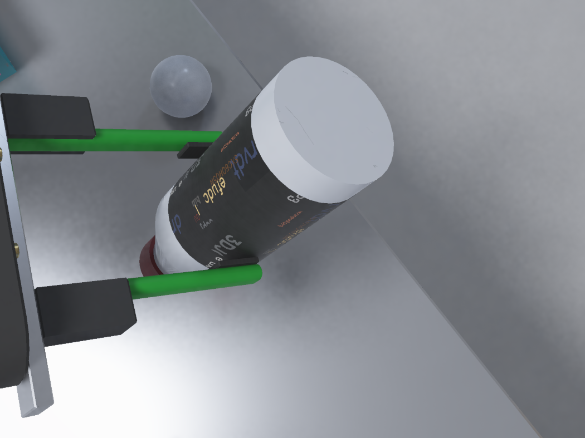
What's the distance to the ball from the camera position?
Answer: 459 mm
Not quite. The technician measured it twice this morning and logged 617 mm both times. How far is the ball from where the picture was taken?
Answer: 617 mm
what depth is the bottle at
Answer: 304 mm
